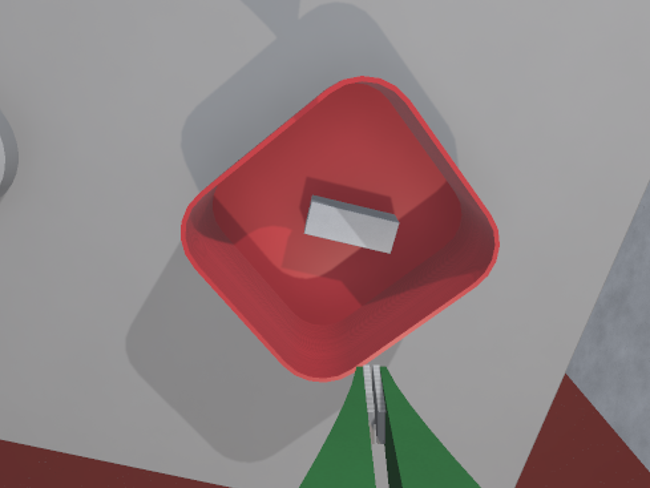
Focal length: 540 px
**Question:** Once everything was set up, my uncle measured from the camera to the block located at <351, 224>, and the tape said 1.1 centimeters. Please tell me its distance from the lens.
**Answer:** It looks closer to 37.6 centimeters, so I'd double-check that 1.1 centimeters.

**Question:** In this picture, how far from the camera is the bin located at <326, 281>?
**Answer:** 41.5 centimeters.

